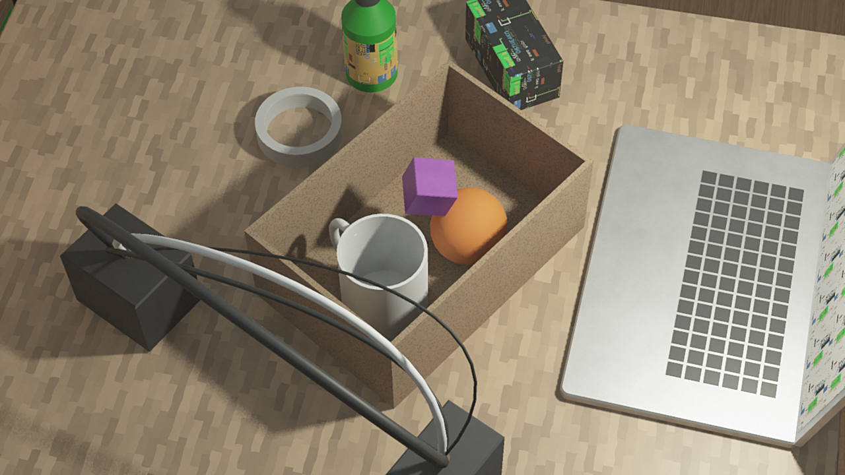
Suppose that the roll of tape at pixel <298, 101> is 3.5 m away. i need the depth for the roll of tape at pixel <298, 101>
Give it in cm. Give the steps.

Distance ~ 350.0 cm (given)
No estimate is needed, so the answer is 350.0 cm.
